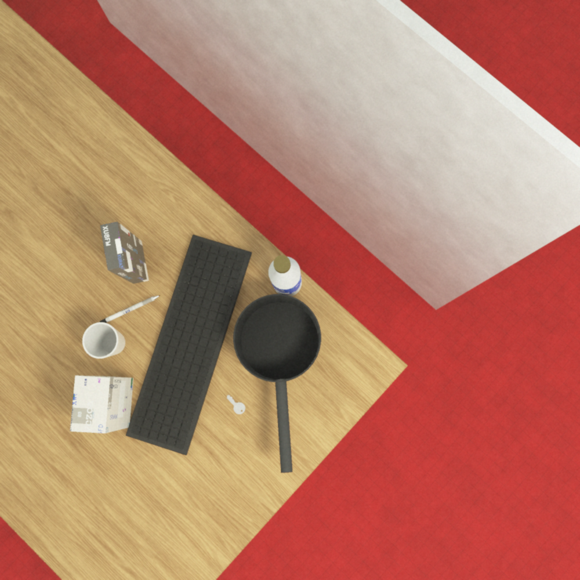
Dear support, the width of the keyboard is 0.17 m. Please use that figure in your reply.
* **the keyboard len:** 0.57 m
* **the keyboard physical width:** 0.17 m
